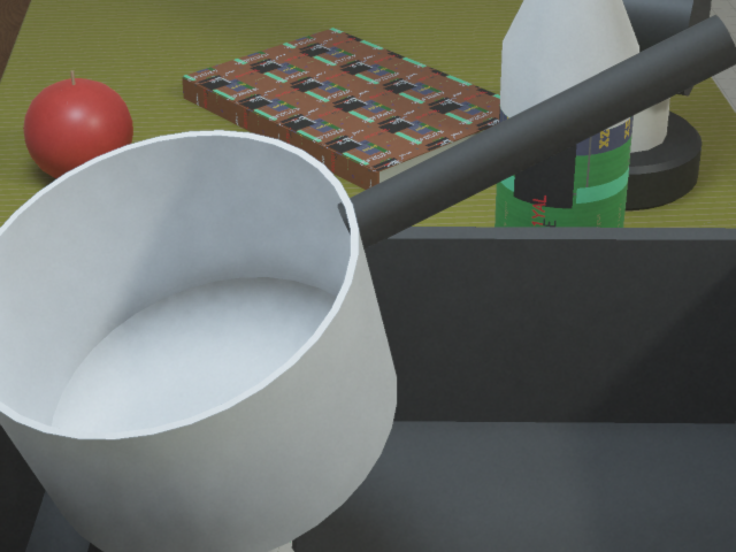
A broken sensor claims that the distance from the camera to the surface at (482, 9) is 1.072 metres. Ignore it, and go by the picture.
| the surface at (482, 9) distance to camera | 1.418 metres. |
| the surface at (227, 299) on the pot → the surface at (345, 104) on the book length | 0.483 metres. |
